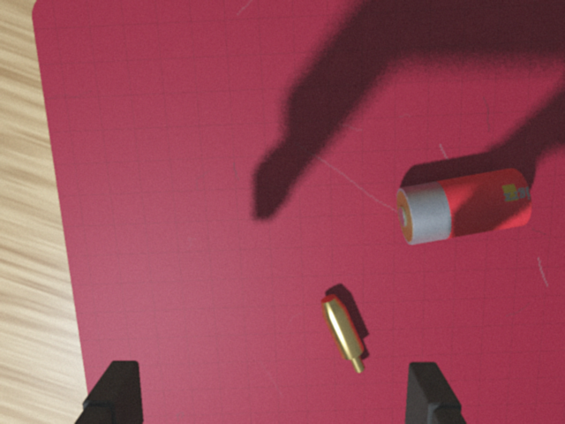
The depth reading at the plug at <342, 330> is 0.207 metres.
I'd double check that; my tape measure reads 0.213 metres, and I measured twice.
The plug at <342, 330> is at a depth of 0.213 metres.
